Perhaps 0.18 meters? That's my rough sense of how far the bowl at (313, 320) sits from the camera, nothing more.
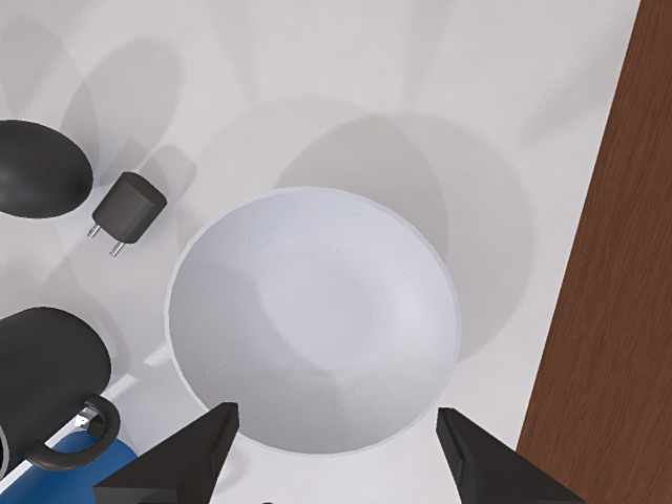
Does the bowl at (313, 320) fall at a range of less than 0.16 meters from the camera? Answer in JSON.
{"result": false}
